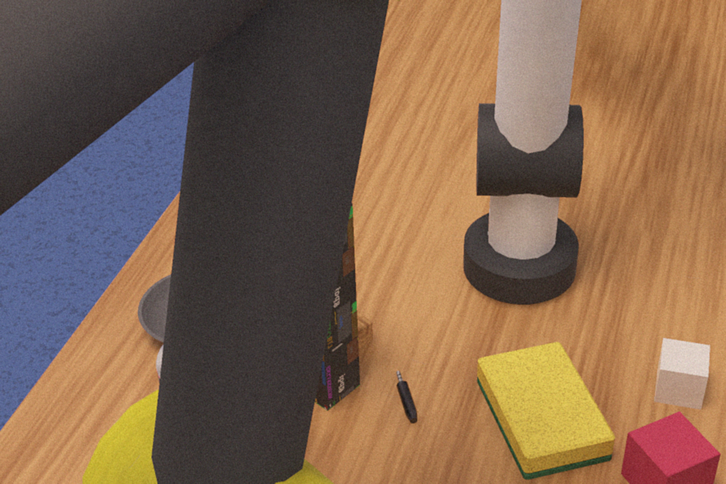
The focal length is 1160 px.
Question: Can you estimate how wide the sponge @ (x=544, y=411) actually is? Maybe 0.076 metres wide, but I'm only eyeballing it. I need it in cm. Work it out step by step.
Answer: Depth ≈ 82.3 cm
Opposite edges: (501, 430), (586, 389)
Size in pixels = √((586 − 501)² + (430 − 389)²) = 94 px
Real size = depth × size in pixels / focal length = 82.3 × 94 / 1160 = 6.7 cm
